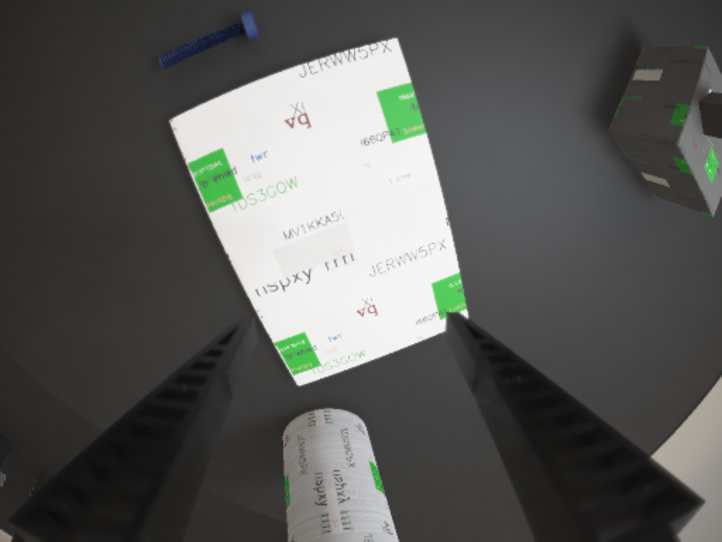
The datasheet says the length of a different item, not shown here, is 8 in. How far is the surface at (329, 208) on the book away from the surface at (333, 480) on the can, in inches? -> ~6.2 in
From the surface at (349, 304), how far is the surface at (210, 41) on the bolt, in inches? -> 6.4 in
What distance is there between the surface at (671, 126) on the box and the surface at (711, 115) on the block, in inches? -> 1.3 in or so.
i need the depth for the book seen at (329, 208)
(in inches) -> 7.3 in from the camera.
